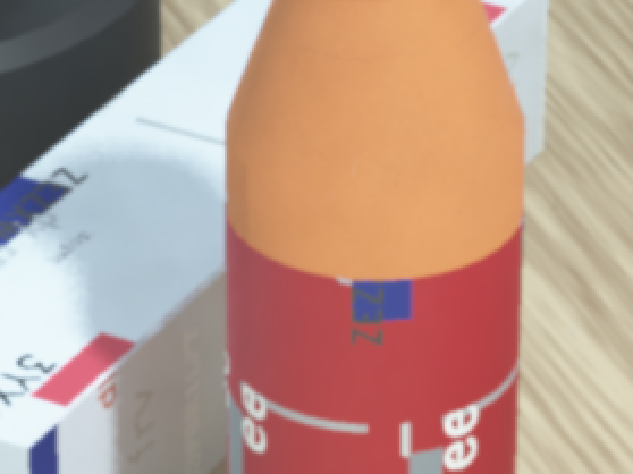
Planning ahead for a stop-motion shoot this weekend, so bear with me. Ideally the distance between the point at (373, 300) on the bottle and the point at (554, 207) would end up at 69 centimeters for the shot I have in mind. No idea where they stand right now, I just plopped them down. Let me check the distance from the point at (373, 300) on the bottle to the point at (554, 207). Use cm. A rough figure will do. 19
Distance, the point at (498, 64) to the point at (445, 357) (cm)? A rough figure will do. 5
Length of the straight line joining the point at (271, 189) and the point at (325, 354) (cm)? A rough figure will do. 3
